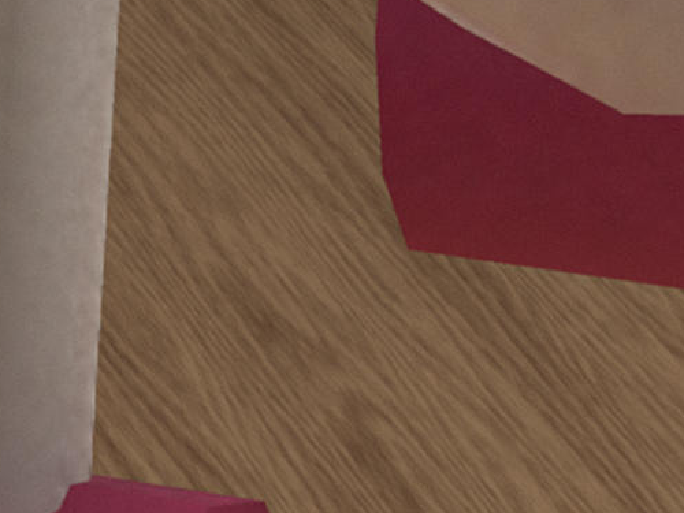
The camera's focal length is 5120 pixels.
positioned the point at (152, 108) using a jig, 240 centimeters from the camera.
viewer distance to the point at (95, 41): 46.6 centimeters
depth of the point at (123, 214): 229.2 centimeters
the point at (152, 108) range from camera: 240 centimeters
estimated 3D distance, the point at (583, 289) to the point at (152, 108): 27.1 centimeters
